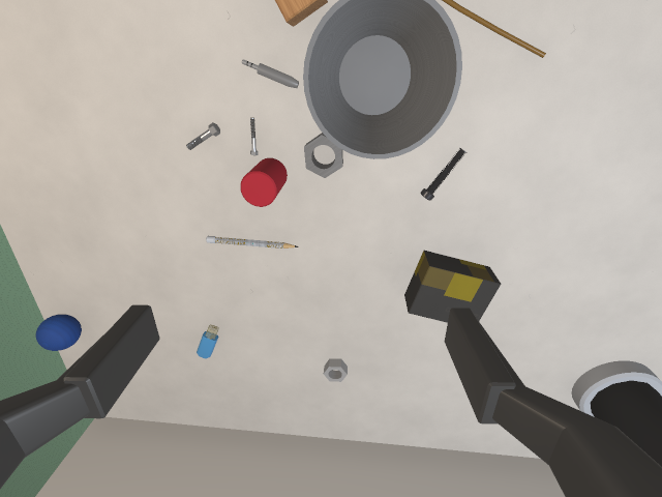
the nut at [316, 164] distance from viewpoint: 29.8 cm
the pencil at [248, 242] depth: 34.6 cm
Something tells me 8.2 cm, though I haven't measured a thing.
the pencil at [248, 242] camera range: 34.6 cm
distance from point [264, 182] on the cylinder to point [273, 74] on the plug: 8.7 cm
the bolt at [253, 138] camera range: 29.8 cm
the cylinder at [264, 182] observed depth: 27.1 cm
